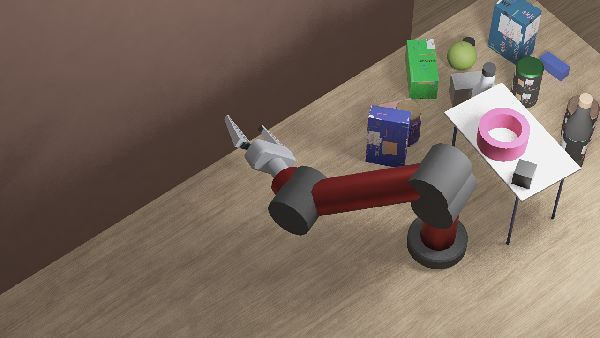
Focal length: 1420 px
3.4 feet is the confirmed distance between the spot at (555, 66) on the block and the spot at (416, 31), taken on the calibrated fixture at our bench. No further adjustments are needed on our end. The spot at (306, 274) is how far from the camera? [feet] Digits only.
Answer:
10.5
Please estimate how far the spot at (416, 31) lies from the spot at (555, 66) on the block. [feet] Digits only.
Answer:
3.4
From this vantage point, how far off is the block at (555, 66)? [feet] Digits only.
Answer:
11.5
